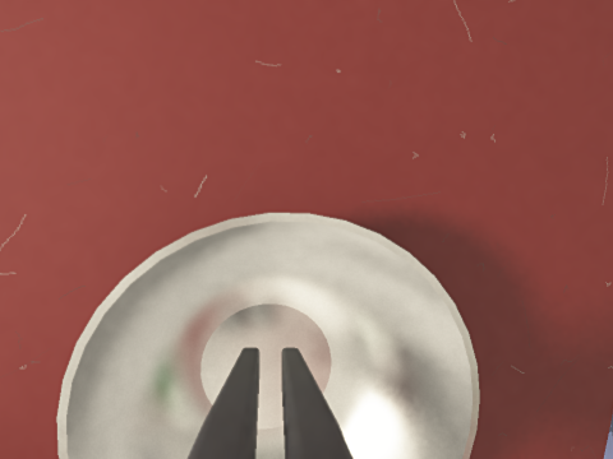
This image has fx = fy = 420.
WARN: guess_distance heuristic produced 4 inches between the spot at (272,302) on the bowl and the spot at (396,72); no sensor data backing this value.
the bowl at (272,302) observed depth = 7.9 inches
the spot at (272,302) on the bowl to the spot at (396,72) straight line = 4.9 inches
